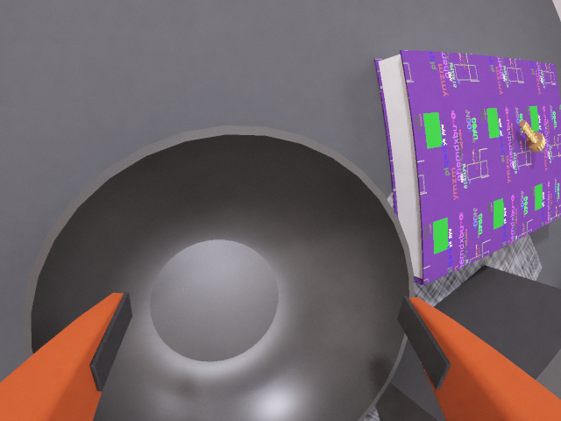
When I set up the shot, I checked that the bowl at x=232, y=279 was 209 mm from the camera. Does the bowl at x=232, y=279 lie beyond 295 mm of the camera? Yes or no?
no
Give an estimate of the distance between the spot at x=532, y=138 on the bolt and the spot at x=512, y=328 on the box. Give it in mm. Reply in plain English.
Straight line: 151 mm.
